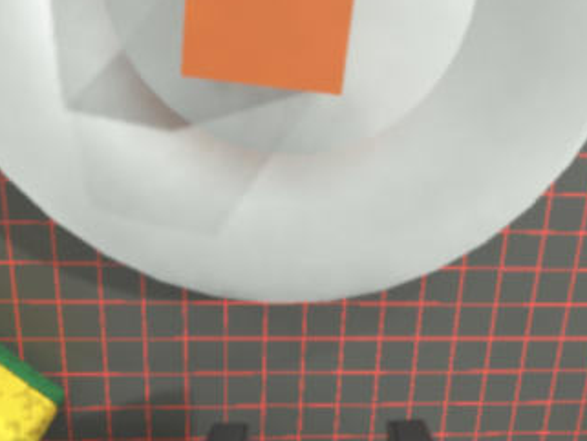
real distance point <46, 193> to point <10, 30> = 0.04 meters.
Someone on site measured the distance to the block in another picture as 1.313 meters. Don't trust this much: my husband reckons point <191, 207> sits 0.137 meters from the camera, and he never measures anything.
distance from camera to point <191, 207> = 0.145 meters.
